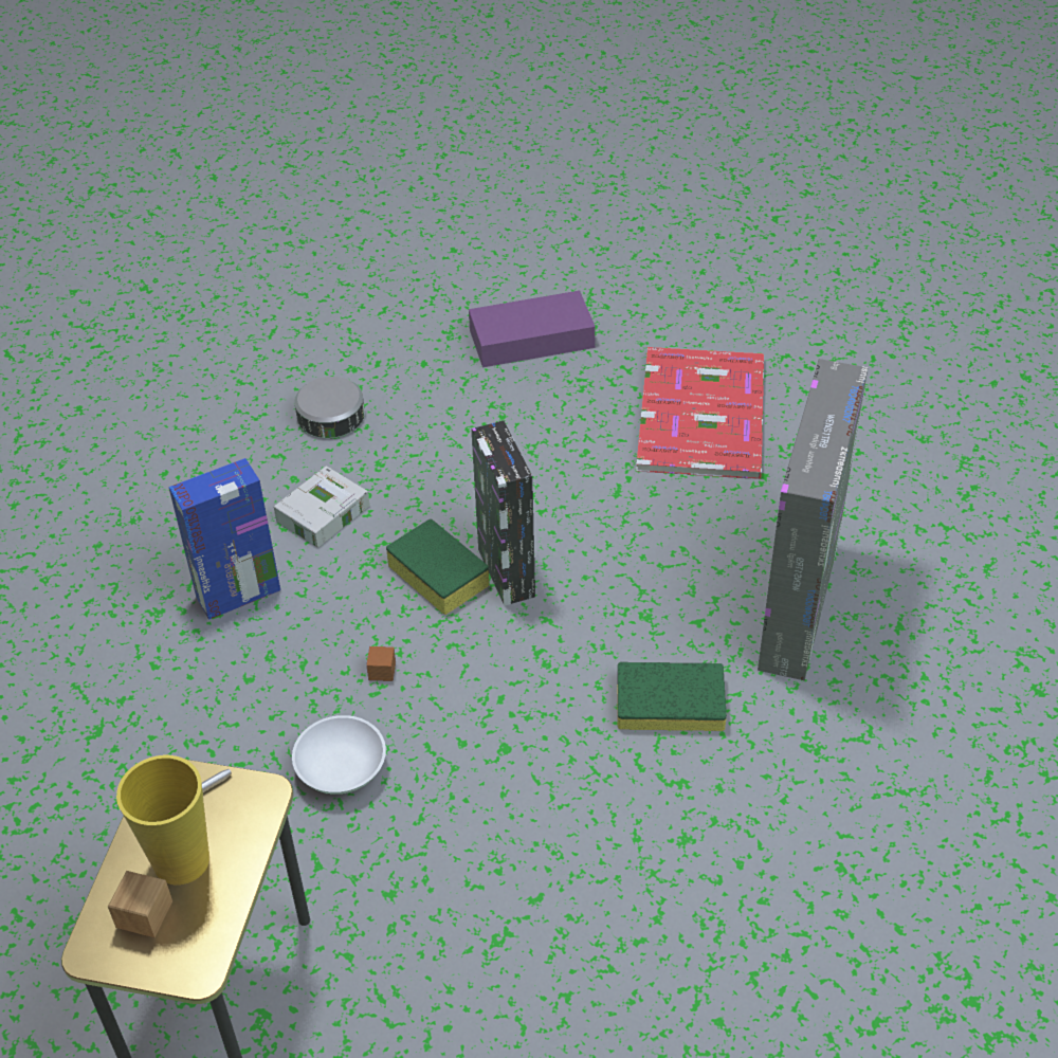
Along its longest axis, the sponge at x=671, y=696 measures 0.11 m.
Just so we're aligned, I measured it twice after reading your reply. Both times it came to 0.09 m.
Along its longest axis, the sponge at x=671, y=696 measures 0.09 m.
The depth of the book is 1.63 m.
